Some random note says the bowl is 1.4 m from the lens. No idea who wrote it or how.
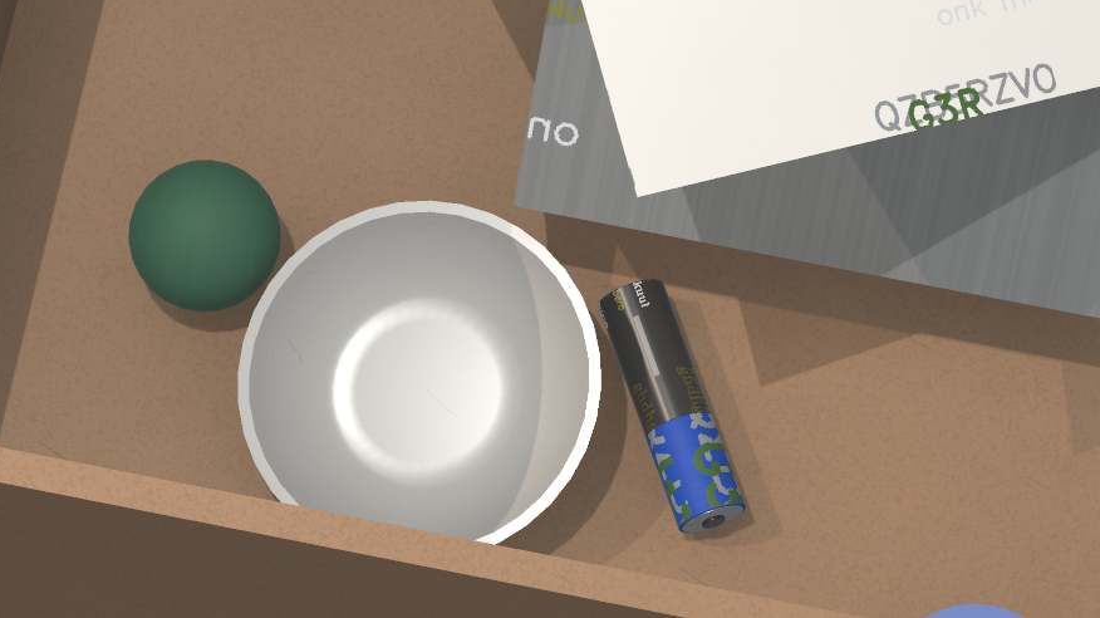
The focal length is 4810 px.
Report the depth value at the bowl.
1.26 m.

